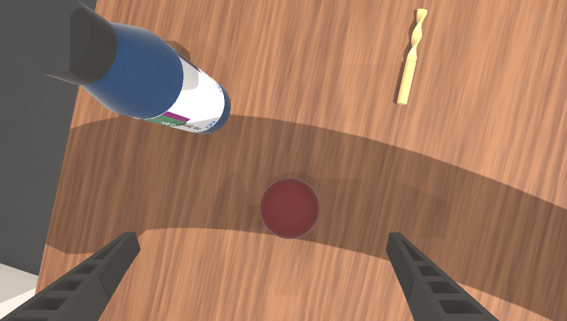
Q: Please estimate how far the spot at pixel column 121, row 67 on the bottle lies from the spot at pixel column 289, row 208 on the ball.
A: 11.6 cm
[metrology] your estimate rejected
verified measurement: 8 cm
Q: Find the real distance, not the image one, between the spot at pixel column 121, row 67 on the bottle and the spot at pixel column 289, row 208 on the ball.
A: 8 cm
